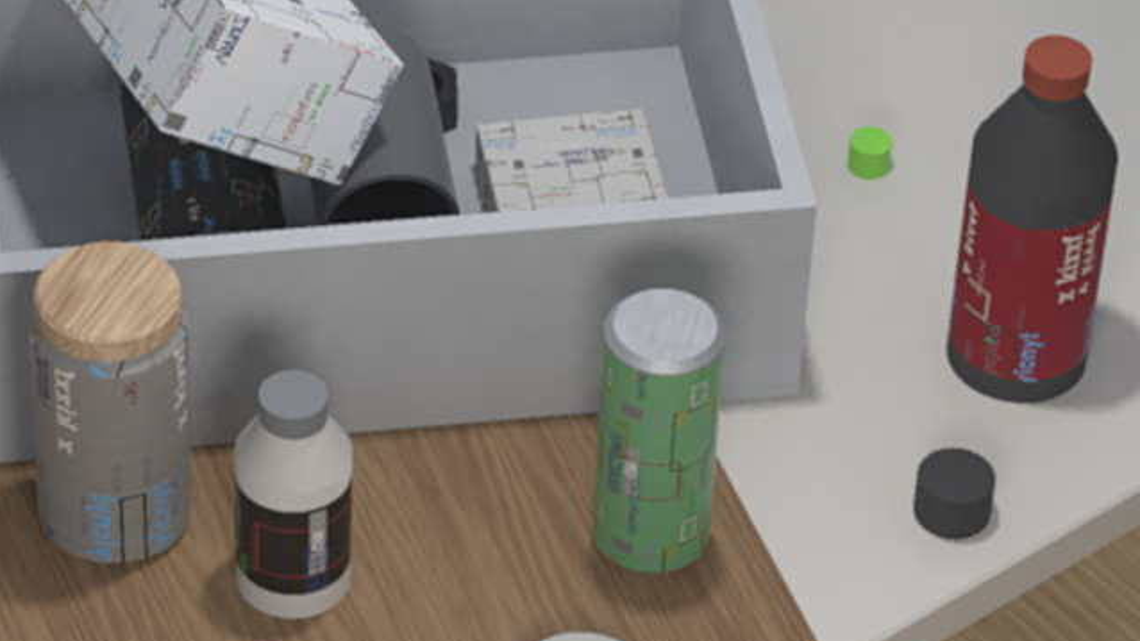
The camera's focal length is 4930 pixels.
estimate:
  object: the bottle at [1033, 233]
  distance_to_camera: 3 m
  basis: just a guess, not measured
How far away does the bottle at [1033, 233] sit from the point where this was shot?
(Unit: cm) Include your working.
Real span ≈ 6.4 cm
Edges: (964, 208), (1106, 229)
Span in the image = √((1106 − 964)² + (229 − 208)²) = 144 px
Depth = focal length × real span / span in the image = 4930 × 6.4 / 144 = 219.1 cm
